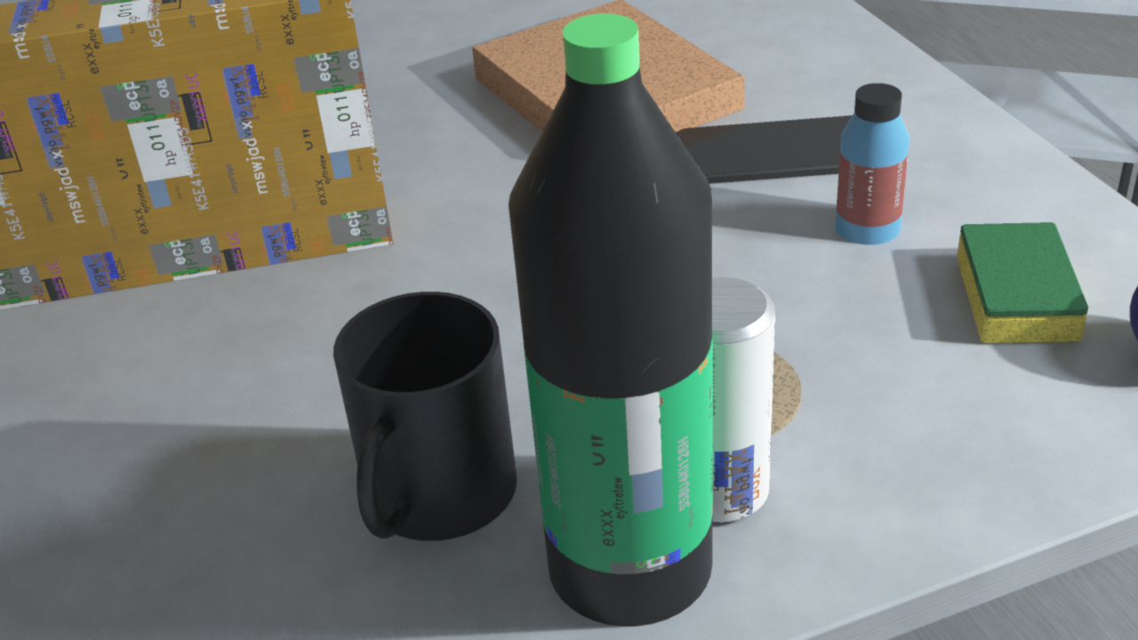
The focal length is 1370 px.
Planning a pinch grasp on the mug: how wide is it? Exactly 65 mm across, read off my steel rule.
65 mm
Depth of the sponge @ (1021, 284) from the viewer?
It's 655 mm away.
